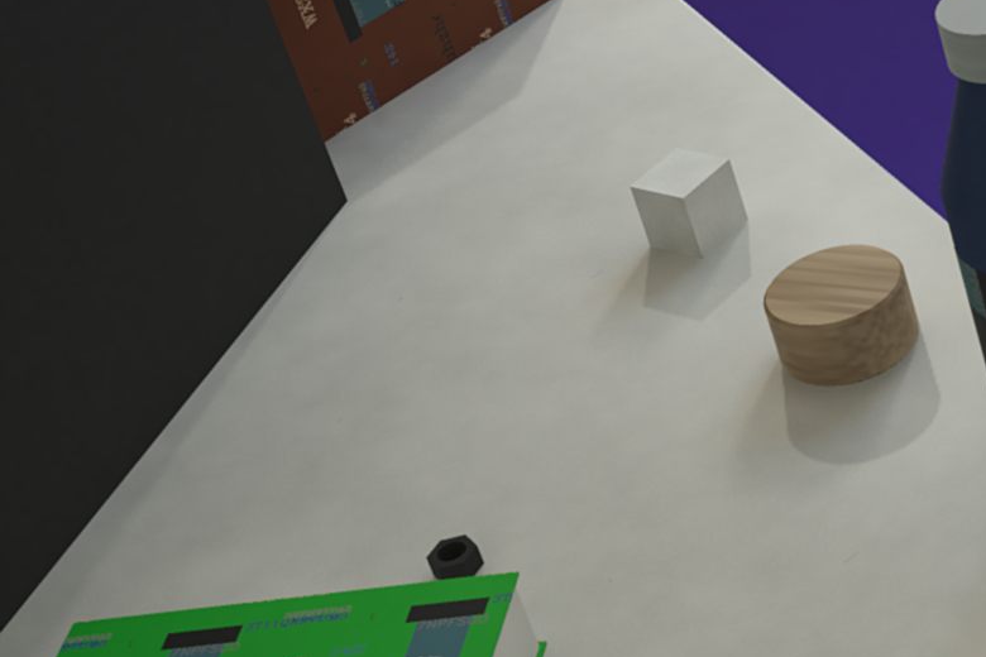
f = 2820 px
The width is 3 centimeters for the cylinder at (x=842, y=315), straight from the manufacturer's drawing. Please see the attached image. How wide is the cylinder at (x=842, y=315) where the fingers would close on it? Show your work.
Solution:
True size = 3.0 cm (as stated)
No estimate is needed, so the answer is 3.0 cm.
